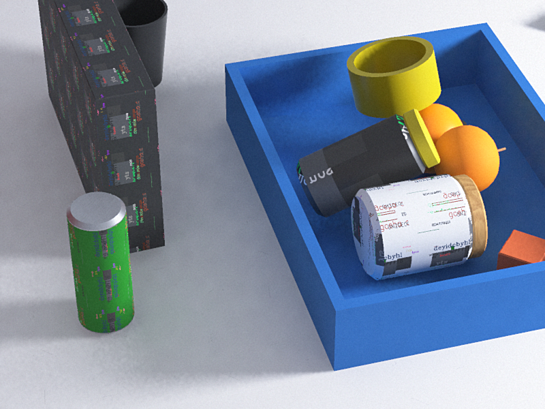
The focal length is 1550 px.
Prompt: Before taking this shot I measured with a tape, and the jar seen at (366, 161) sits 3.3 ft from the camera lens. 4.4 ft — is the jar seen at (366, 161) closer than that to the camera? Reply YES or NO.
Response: YES

